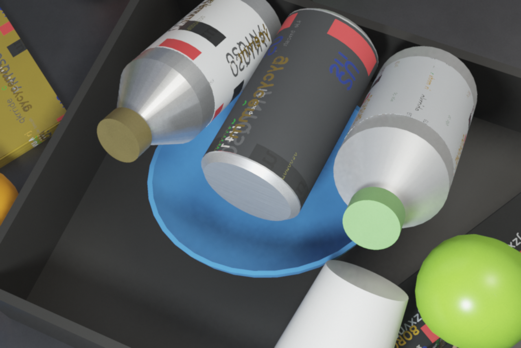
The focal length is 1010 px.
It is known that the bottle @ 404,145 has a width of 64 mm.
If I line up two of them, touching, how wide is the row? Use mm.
128 mm
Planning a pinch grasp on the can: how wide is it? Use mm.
66 mm
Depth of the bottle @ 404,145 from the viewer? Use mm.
545 mm
